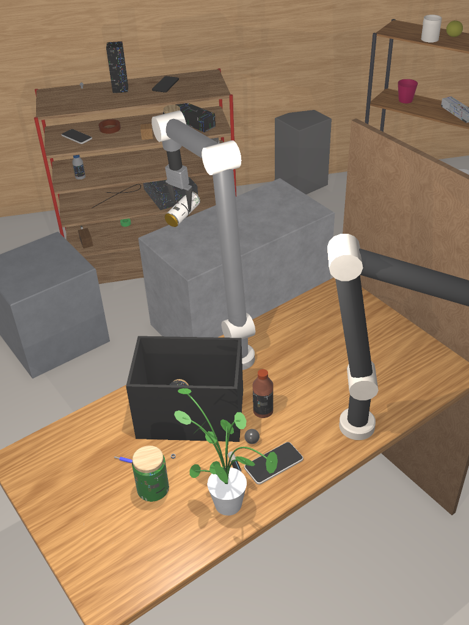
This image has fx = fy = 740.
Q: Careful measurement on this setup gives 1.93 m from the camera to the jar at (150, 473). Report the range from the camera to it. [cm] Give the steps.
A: Distance ≈ 193.0 cm (from the question)
So the depth is 193.0 cm.
